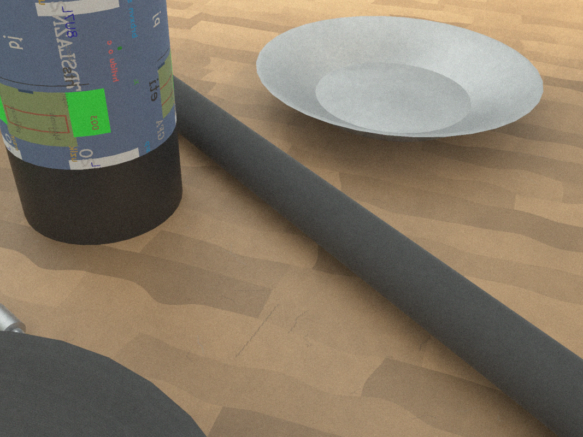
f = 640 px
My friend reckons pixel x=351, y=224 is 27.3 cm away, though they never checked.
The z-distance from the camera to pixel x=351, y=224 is 26.1 cm.
